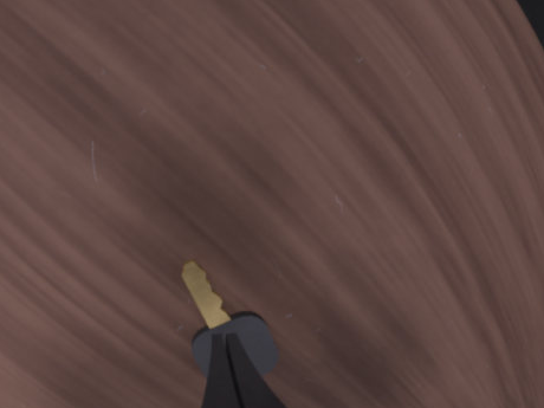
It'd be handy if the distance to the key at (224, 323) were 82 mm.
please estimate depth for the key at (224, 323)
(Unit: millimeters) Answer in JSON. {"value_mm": 107}
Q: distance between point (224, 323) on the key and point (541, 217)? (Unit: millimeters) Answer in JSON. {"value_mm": 143}
